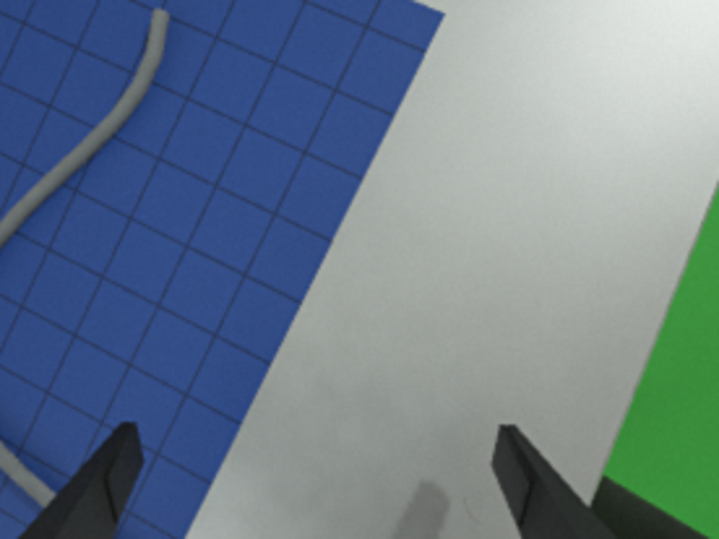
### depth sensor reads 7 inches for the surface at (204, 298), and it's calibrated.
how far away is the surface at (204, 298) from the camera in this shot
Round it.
7 inches

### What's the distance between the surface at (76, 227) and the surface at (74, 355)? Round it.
about 2 inches

